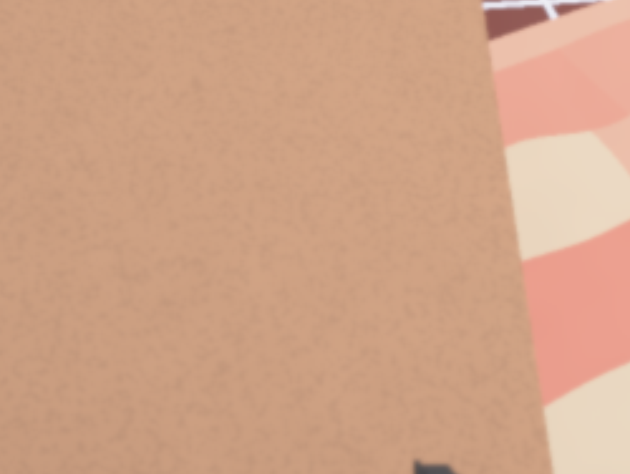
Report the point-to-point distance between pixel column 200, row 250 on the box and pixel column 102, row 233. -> Approximately 1.7 cm
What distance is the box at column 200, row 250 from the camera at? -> Approximately 17.8 cm
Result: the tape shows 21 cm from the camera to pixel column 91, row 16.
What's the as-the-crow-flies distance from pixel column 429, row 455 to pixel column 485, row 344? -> Approximately 2.3 cm
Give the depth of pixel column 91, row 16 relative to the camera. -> 21 cm
